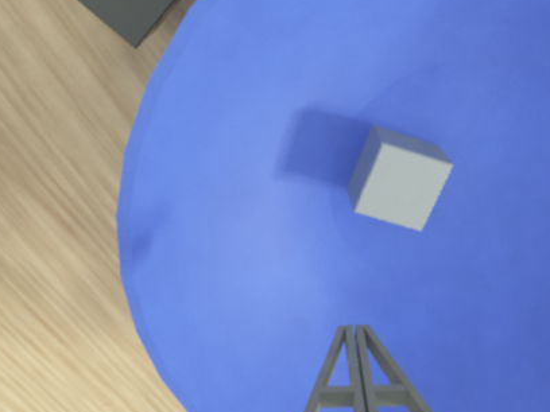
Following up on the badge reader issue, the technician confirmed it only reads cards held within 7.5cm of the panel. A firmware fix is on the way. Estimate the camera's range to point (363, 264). 19.2cm.
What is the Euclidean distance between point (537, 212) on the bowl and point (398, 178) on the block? 5.8cm.
